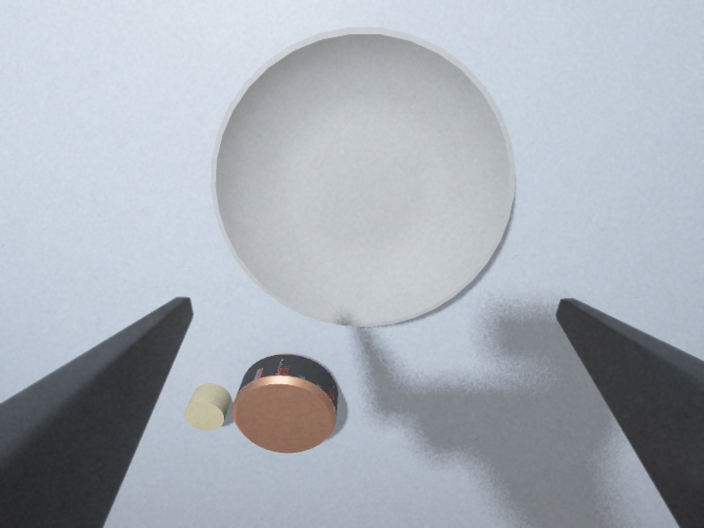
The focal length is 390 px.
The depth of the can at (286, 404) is 0.305 m.
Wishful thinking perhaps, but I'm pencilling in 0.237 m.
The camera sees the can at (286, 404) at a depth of 0.305 m.
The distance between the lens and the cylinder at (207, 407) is 0.327 m.
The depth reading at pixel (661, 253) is 0.282 m.
